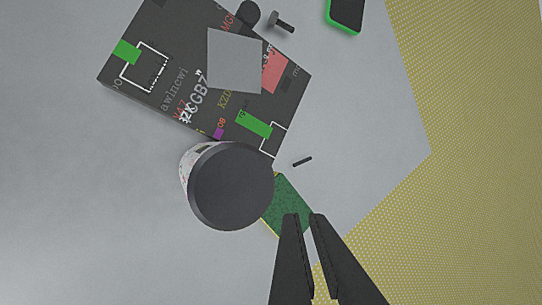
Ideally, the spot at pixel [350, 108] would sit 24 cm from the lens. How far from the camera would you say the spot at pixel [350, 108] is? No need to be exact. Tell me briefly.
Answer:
It's about 36 cm away.
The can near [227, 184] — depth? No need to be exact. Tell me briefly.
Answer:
Roughly 16 cm.
